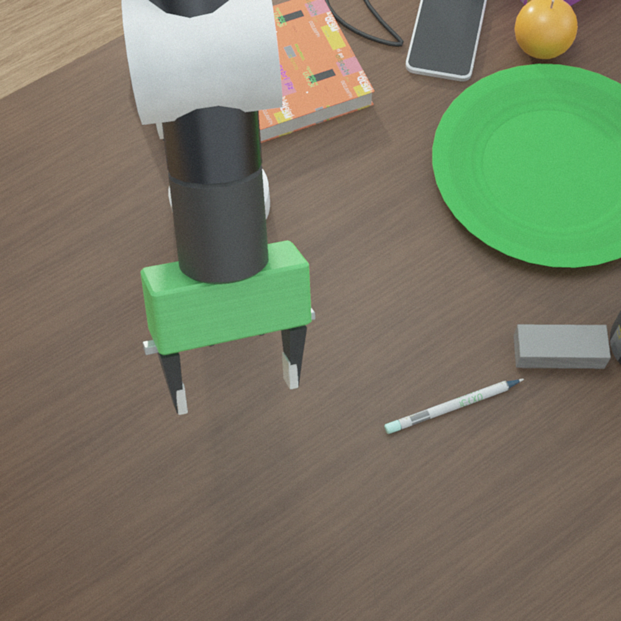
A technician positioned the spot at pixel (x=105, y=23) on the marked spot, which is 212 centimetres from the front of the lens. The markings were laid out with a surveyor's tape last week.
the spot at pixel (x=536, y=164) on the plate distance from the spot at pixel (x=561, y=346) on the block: 22 centimetres
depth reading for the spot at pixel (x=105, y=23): 212 centimetres
